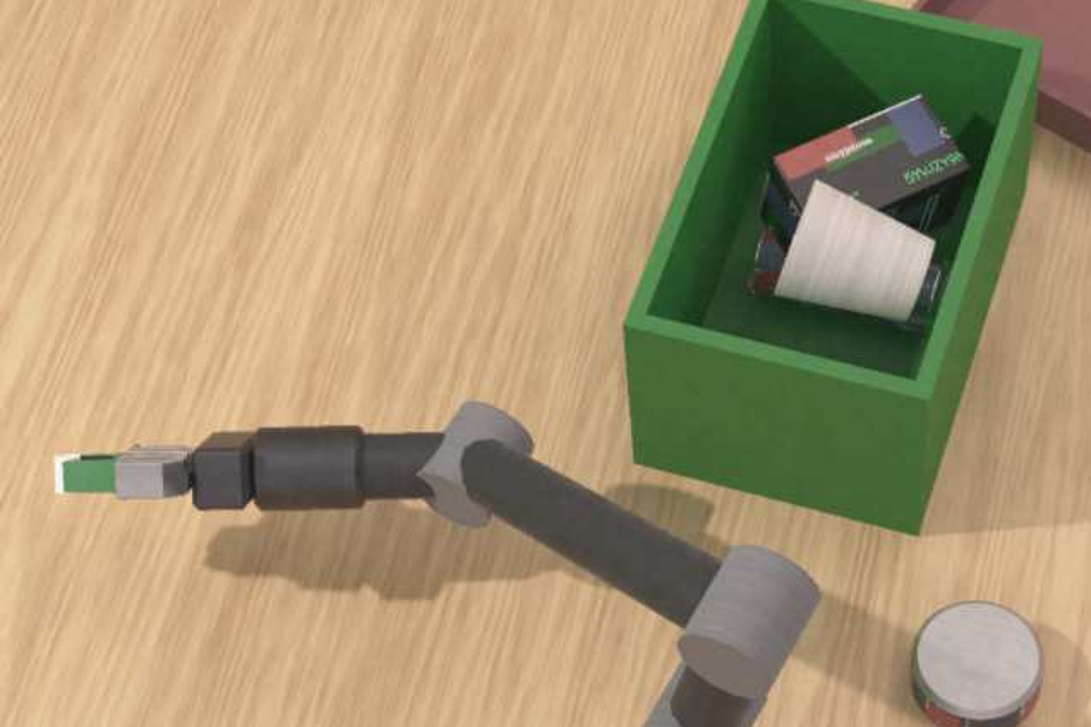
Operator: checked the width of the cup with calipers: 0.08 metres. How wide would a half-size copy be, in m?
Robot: 0.04 metres
